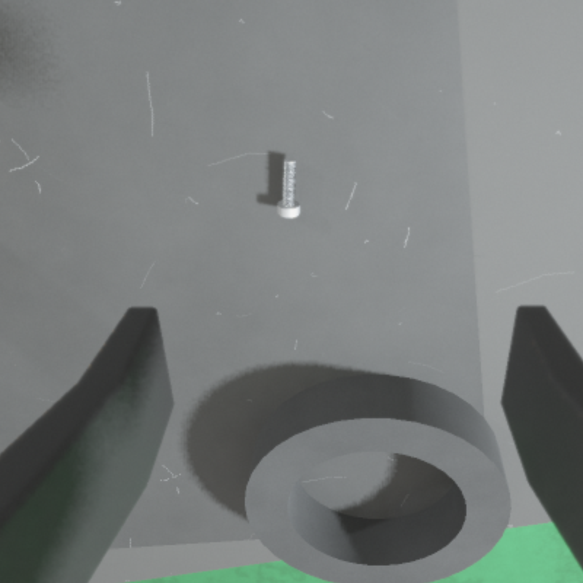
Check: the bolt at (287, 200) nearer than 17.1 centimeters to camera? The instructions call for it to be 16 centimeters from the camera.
No.

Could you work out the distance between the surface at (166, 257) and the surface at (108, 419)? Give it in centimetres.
Roughly 14.5 centimeters.

